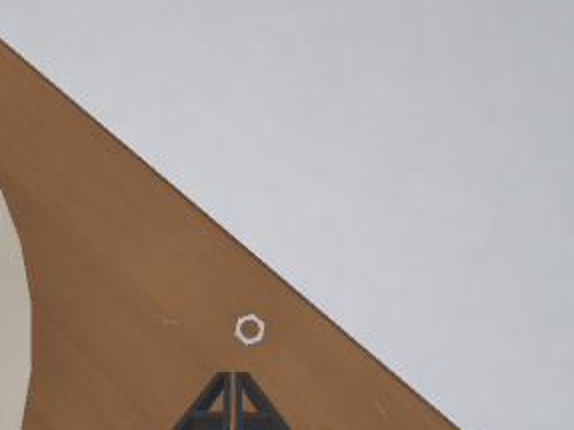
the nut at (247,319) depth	19 cm
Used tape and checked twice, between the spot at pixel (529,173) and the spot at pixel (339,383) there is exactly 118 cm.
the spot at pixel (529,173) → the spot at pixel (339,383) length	118 cm
